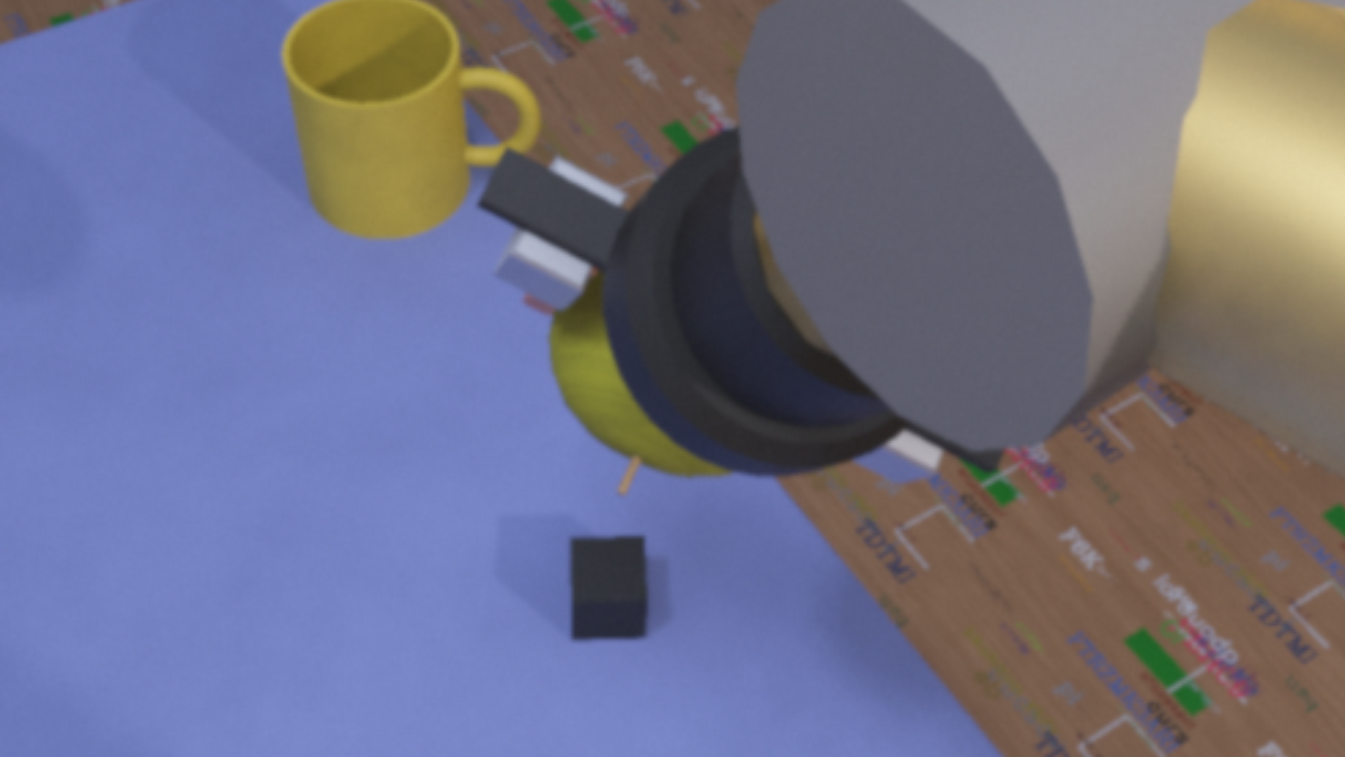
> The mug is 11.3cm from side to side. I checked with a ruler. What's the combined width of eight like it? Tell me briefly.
That comes to 90.4cm.
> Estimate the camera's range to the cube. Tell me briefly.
In camera coordinates, the cube has a depth of 65cm.
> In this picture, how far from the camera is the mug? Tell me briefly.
The depth at the mug is 75.4cm.
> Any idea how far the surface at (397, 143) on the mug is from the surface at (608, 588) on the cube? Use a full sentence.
The Euclidean distance from the surface at (397, 143) on the mug to the surface at (608, 588) on the cube measures 24cm.
